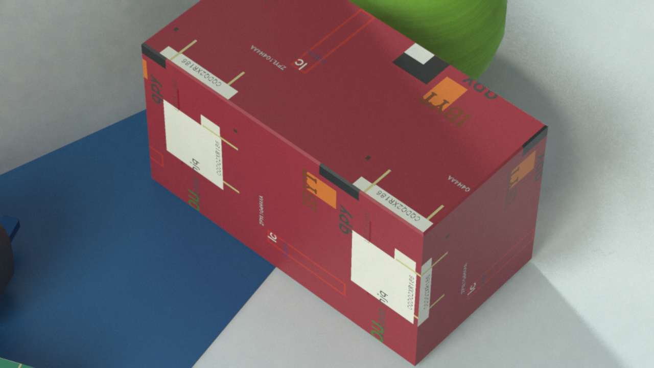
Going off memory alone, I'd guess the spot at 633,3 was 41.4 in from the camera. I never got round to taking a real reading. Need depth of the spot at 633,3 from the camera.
Looks like 34.8 in.
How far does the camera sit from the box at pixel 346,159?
The camera is 28.7 in from the box at pixel 346,159.
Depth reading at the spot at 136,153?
The depth is 32.6 in.
